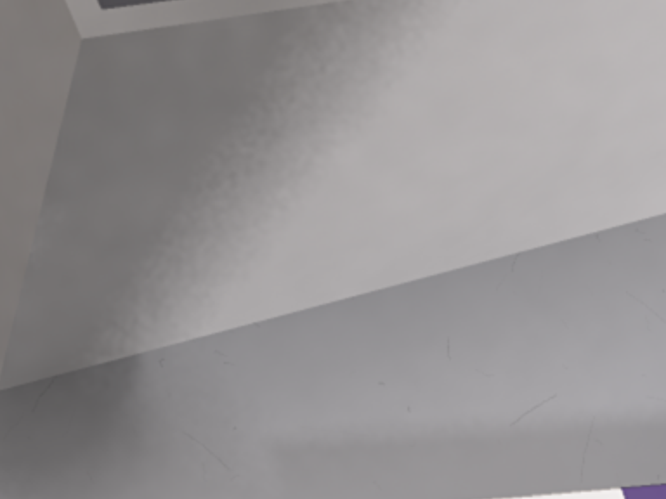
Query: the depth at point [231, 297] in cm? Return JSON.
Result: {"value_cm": 40}
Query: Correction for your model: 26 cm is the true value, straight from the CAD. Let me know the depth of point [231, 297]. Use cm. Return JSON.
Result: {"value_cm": 26}
